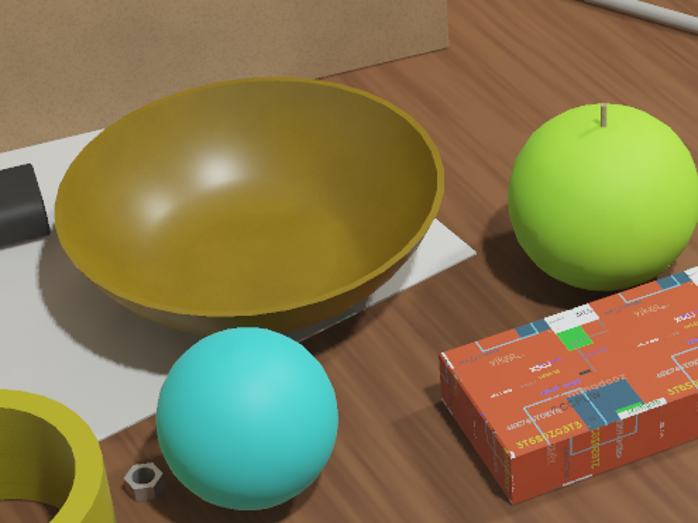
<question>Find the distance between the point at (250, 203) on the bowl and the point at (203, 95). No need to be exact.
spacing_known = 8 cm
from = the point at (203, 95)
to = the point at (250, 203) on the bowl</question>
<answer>Straight line: 8 cm.</answer>
